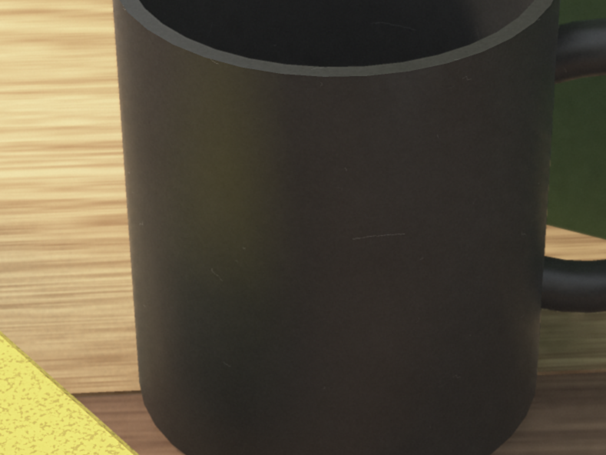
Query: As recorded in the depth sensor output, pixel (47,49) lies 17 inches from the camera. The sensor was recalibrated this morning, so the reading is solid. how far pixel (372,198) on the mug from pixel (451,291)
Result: 0.9 inches
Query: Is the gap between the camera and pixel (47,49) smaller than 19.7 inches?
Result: Yes
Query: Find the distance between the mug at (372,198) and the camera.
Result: 11.5 inches
